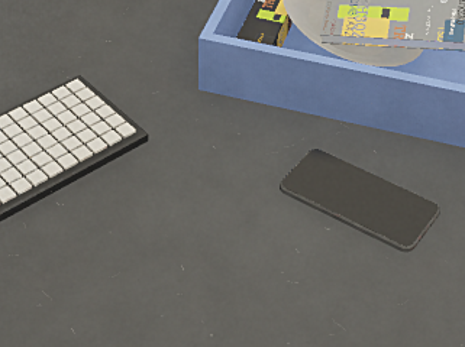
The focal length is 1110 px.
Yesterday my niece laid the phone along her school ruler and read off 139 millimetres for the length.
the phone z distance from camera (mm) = 1039
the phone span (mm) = 139
